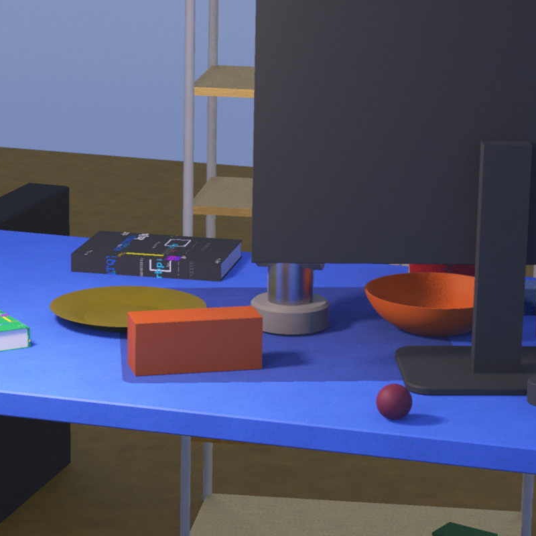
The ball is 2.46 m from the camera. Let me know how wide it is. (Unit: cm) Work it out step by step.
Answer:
Distance from the camera: about 246.0 cm, as given
Edge pixels: (381, 388), (407, 414)
Size in pixels = sqrt((407 - 381)^2 + (414 - 388)^2) = 37 px
Focal length: about 2040 px
Physical size = distance from the camera * size in pixels / focal length = 246.0 * 37 / 2040 = 4.5 cm
